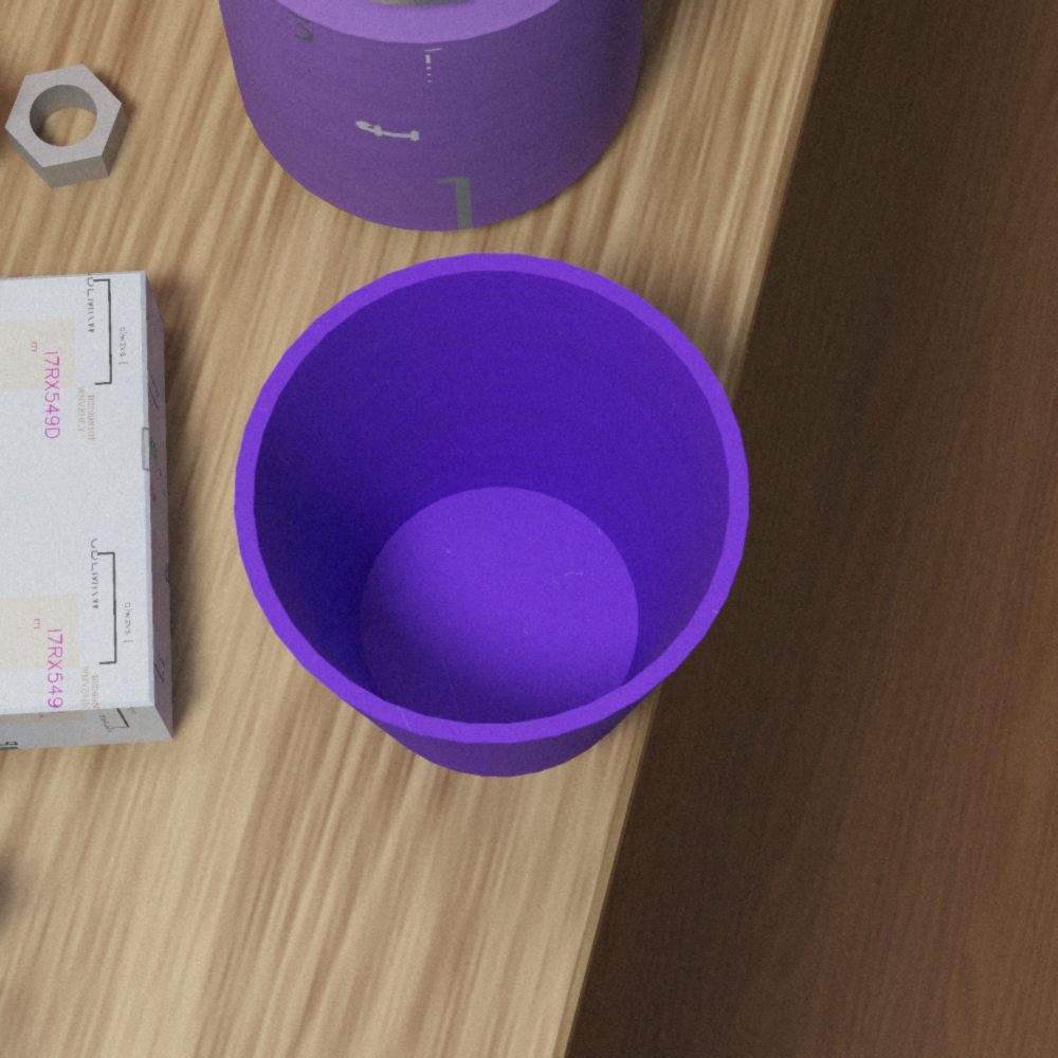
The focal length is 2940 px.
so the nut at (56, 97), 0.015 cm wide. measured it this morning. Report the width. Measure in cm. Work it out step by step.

0.015 cm can't be right, so I'll go by the picture.
Distance from the camera ≈ 55.2 cm
Edge pixels: (9, 138), (124, 114)
Size in the image = √((124 − 9)² + (138 − 114)²) = 117 px
Actual size = distance from the camera × size in the image / focal length = 55.2 × 117 / 2940 = 2.2 cm
